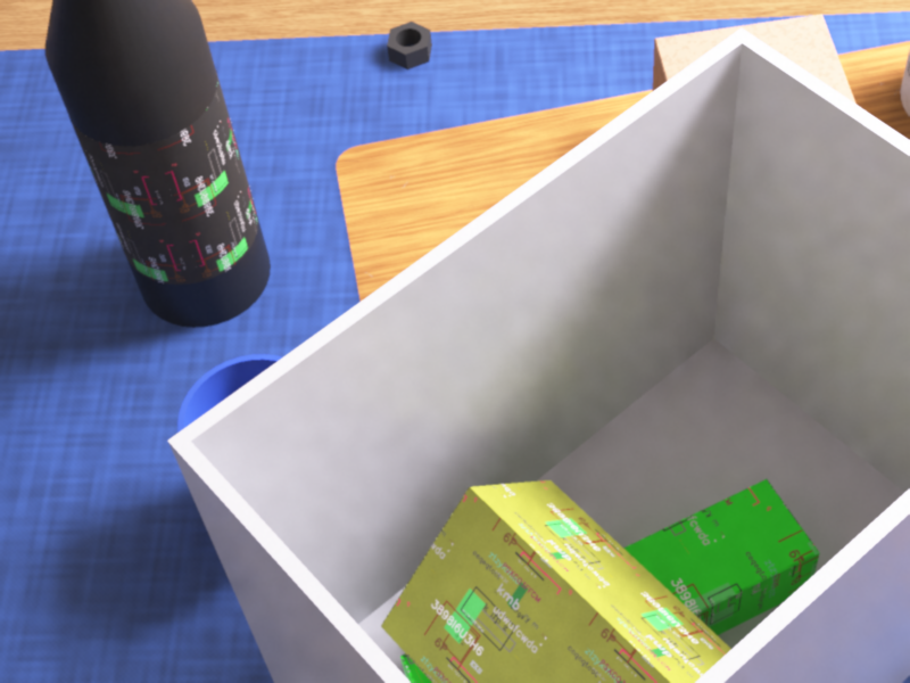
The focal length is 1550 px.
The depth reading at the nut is 39 in.
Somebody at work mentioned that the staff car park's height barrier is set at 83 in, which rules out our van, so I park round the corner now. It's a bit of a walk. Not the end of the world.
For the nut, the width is 1 in.
